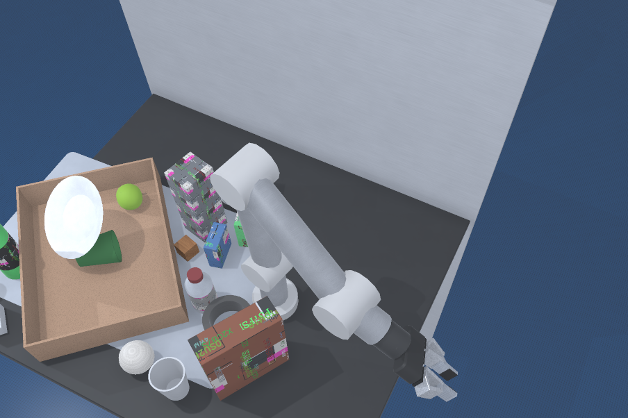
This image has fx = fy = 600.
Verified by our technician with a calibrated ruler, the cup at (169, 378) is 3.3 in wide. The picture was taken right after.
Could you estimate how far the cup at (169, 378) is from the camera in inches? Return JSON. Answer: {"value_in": 47.2}
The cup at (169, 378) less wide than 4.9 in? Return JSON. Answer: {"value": true}
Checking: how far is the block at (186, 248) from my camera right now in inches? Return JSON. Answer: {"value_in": 52.4}
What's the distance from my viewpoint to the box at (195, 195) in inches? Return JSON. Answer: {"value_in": 48.9}
